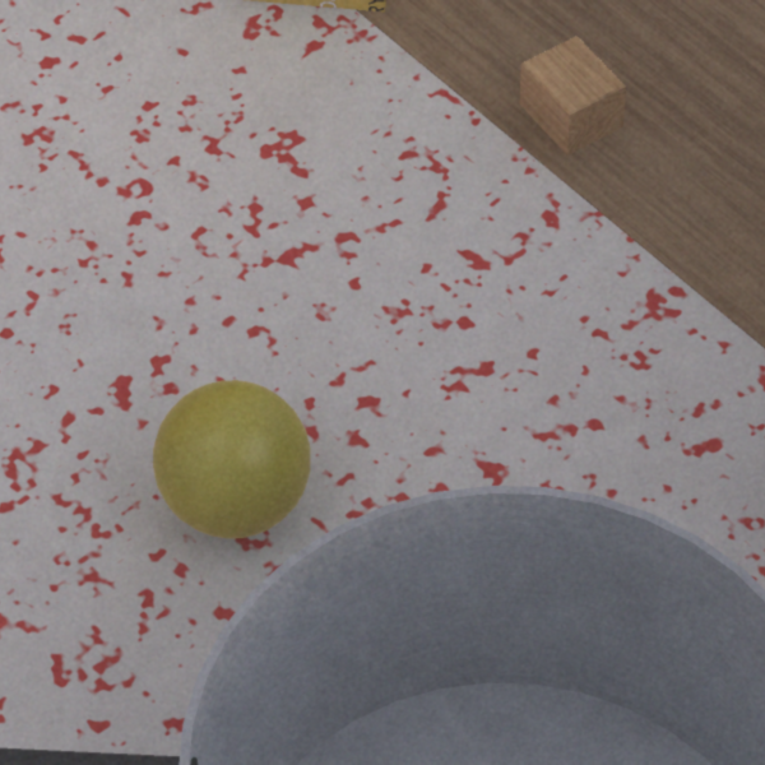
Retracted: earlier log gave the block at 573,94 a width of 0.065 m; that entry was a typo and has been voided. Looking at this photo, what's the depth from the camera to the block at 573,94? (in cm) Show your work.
True span ≈ 4.2 cm
Opposite edges: (536, 56), (608, 134)
Apparent span = √((608 - 536)² + (134 - 56)²) = 106 px
Focal length ≈ 2940 px
Distance = focal length · true span / apparent span = 2940 · 4.2 / 106 = 116.5 cm
